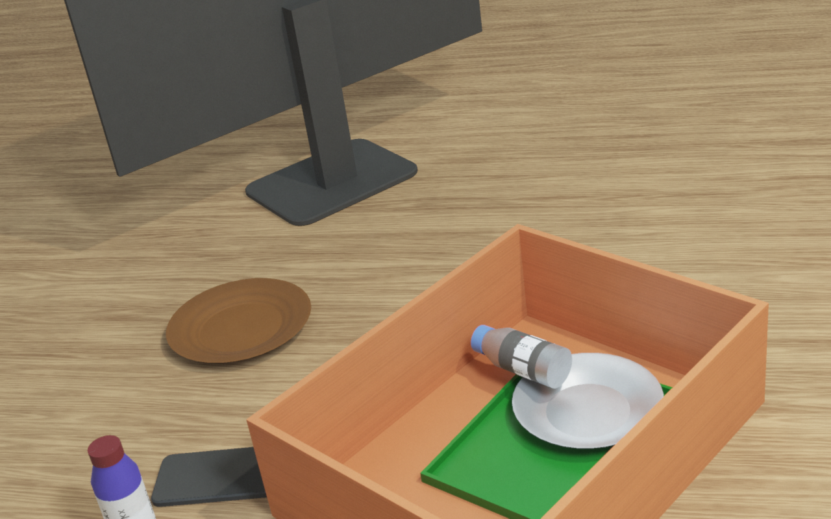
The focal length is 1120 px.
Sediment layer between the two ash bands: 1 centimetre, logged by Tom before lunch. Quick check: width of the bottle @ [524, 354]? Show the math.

Depth ≈ 114.2 cm
Edges: (513, 372), (528, 334)
Size in the image = √((528 − 513)² + (372 − 334)²) = 41 px
Physical size = depth × size in the image ÷ focal length = 114.2 × 41 ÷ 1120 = 4.2 cm
